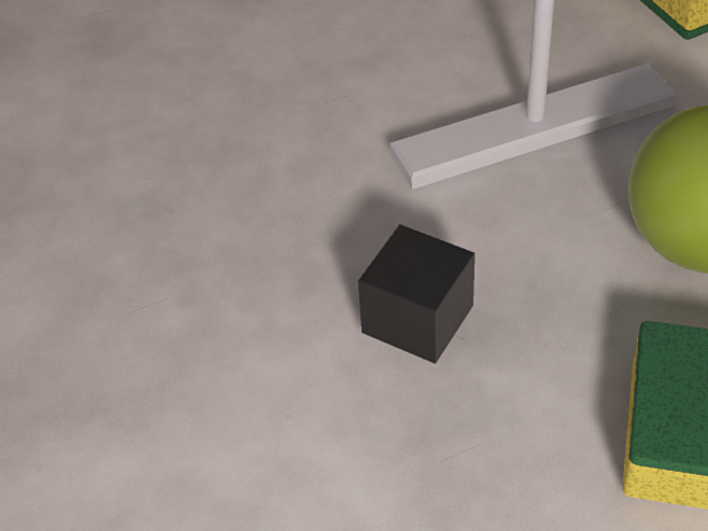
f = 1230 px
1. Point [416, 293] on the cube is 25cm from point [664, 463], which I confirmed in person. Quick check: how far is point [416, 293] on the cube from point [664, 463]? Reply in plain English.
From what you told me, 25cm.
